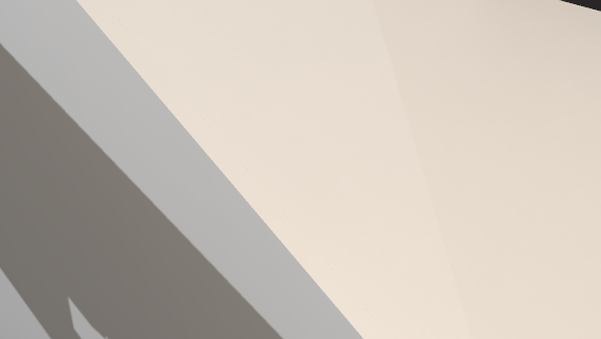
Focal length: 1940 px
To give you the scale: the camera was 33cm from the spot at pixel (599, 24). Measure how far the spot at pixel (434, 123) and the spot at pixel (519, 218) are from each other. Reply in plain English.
Straight line: 2.2cm.
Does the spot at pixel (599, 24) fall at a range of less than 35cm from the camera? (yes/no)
yes
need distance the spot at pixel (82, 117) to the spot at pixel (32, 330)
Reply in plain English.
28cm
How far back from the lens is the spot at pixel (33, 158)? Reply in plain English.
Depth: 45.4cm.
